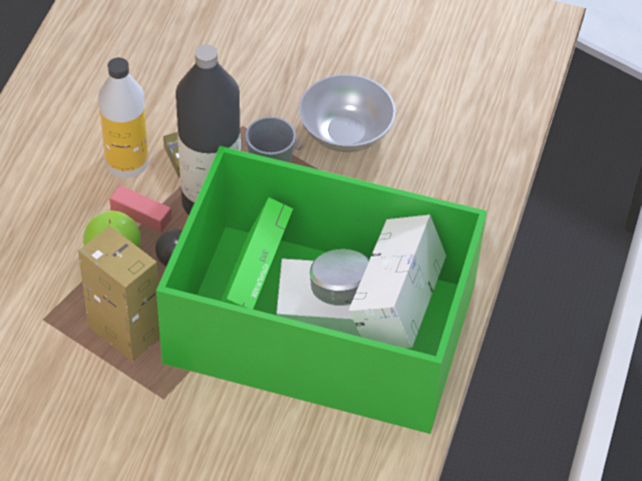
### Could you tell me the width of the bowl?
0.14 m.

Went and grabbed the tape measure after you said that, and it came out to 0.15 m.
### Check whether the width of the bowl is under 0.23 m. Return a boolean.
True

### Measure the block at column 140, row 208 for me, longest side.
0.1 m.

